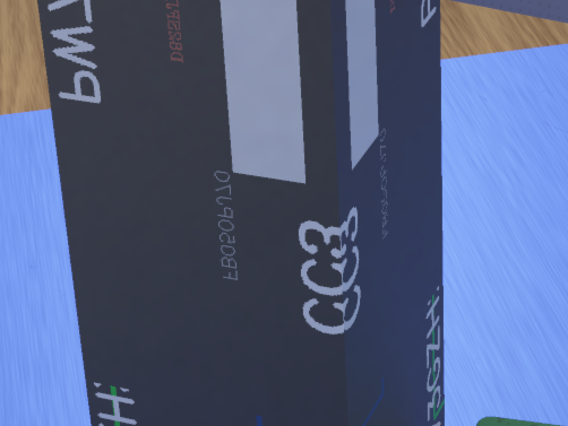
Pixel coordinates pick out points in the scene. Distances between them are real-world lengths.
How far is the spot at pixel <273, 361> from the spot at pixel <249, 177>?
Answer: About 5 cm.
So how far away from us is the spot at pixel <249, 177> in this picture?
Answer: About 41 cm.
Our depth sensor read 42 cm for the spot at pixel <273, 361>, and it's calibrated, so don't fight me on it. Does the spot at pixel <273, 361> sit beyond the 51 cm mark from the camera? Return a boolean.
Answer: False
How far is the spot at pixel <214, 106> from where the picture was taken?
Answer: About 39 cm.
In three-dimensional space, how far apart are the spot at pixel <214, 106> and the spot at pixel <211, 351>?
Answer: About 6 cm.
